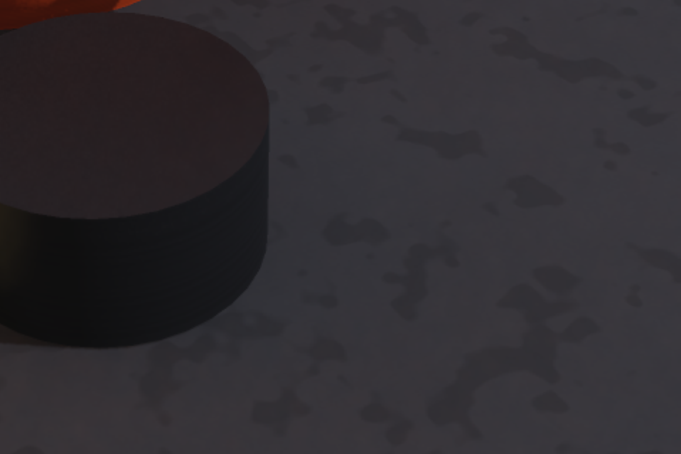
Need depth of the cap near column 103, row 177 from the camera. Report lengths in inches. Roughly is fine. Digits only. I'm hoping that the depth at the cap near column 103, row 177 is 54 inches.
9

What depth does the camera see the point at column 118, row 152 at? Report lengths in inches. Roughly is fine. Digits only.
9

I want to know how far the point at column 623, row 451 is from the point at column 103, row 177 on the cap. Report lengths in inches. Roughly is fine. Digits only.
3

